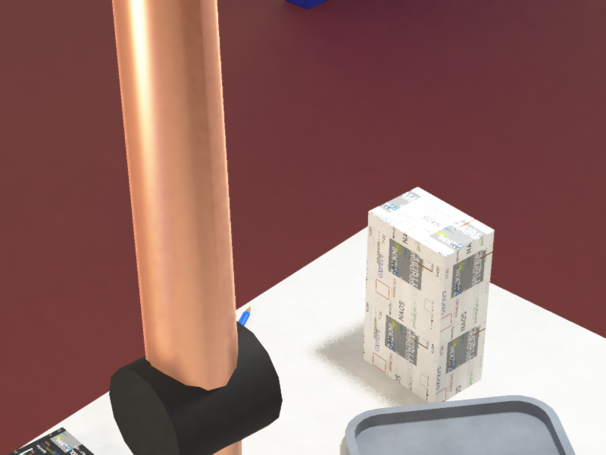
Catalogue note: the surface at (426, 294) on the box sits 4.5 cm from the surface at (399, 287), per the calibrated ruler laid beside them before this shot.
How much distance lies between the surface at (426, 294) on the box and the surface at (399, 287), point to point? It comes to 4.5 cm.
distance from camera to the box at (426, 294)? 197.2 cm.
